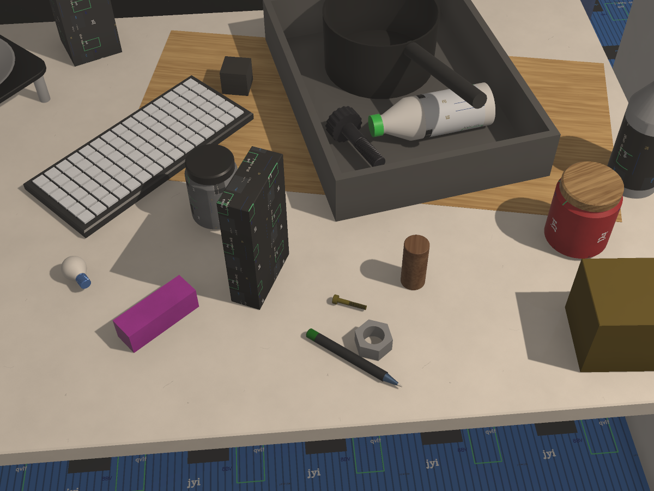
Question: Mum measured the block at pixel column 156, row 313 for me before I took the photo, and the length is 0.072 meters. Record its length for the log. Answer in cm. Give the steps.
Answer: Physical span = 7.2 cm (given)
So the length is 7.2 cm.
